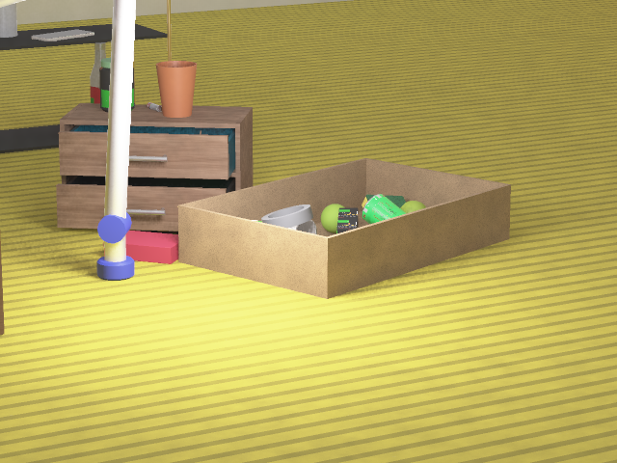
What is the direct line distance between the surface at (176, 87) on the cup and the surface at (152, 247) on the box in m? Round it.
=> 0.5 metres
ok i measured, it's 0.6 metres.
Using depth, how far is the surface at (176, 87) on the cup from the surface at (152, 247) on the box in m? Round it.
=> 0.6 metres
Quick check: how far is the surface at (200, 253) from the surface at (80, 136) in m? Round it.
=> 0.6 metres
